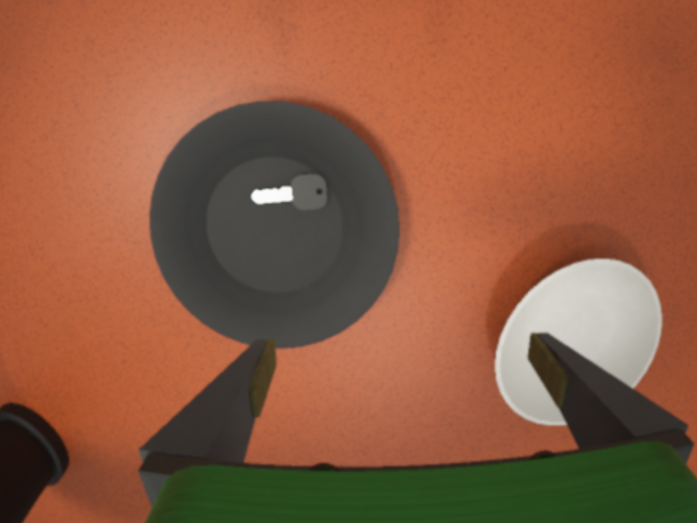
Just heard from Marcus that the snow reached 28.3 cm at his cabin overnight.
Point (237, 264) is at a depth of 30.7 cm.
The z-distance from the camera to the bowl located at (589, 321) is 31.9 cm.
